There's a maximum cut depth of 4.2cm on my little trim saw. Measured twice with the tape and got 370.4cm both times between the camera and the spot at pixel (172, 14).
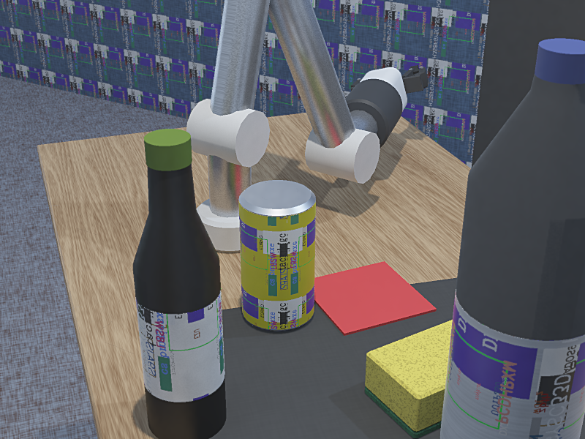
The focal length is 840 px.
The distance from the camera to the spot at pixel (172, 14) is 370.4cm.
